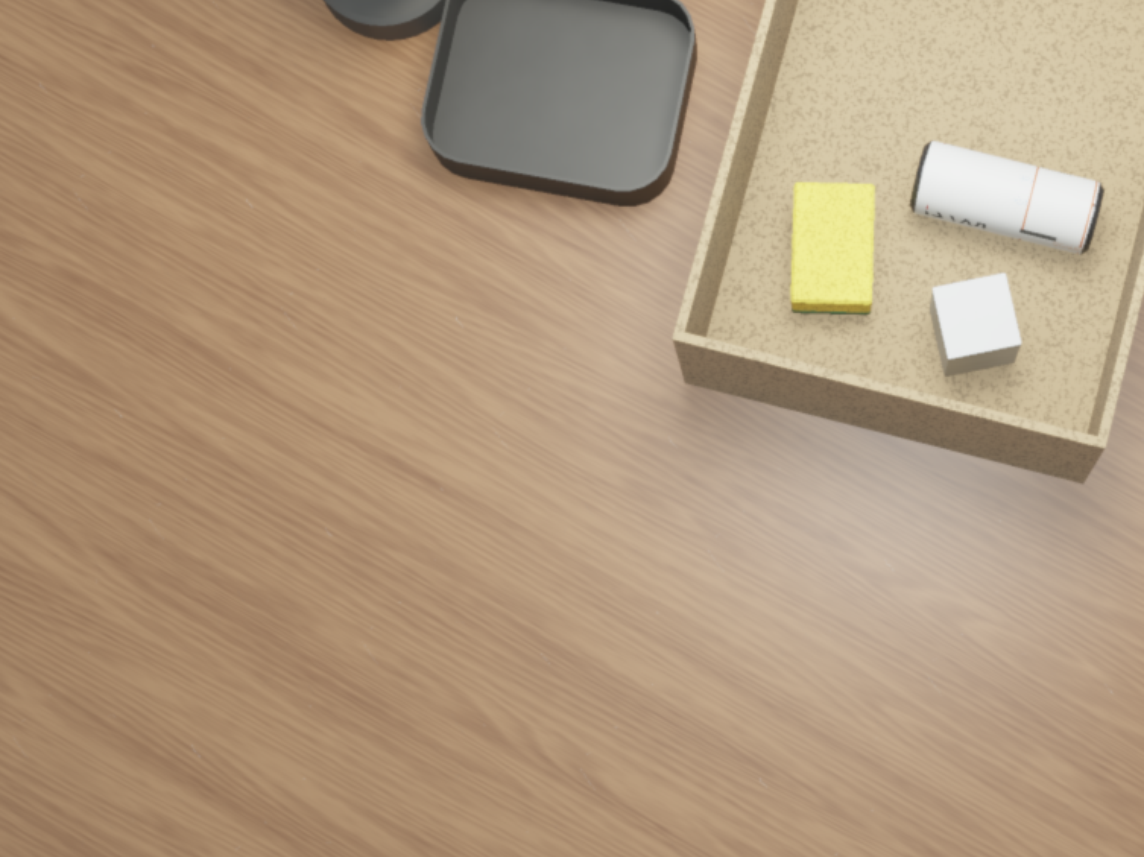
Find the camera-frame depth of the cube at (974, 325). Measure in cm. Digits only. 146
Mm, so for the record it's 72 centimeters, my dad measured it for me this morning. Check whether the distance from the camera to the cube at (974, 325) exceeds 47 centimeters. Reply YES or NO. YES.
